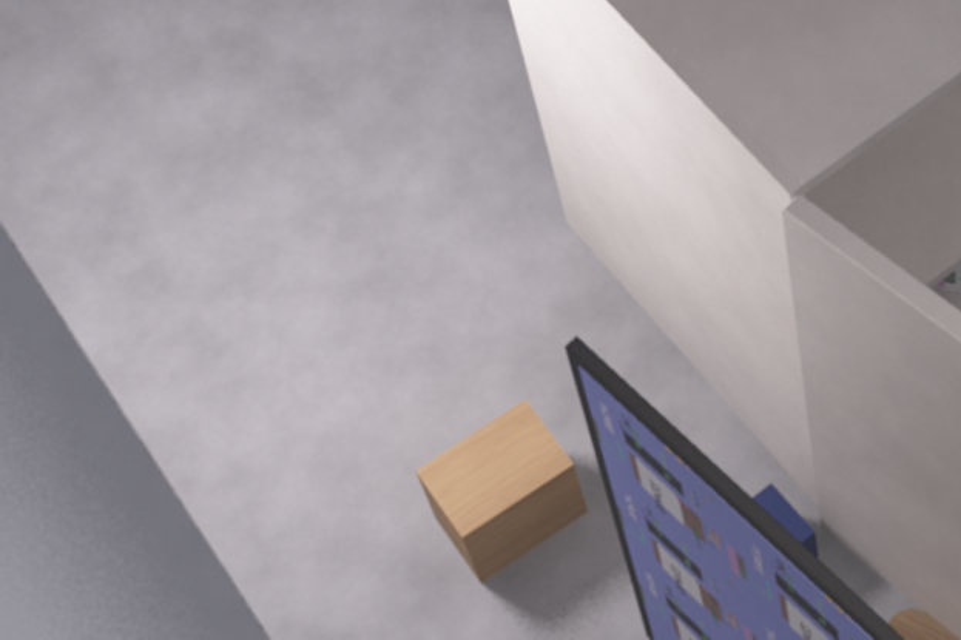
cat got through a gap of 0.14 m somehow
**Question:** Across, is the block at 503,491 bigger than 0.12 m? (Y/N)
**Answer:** N.

